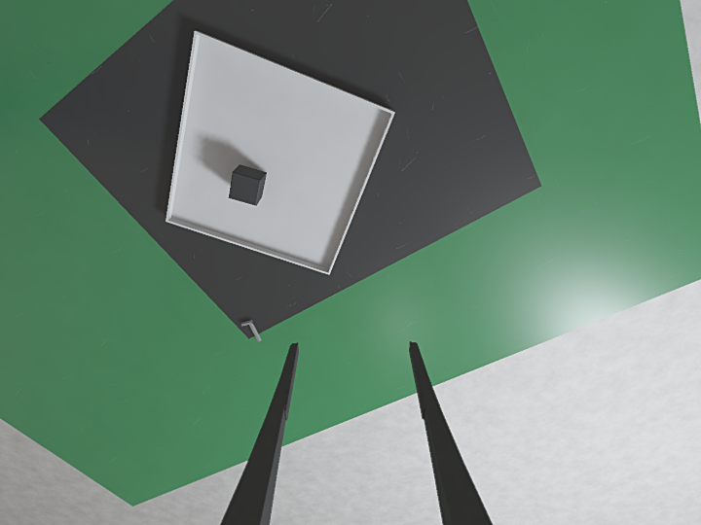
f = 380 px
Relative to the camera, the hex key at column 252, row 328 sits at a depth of 19.5 inches.
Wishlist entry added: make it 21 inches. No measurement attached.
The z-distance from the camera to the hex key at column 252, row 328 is 19.5 inches.
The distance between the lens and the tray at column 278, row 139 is 15.1 inches.
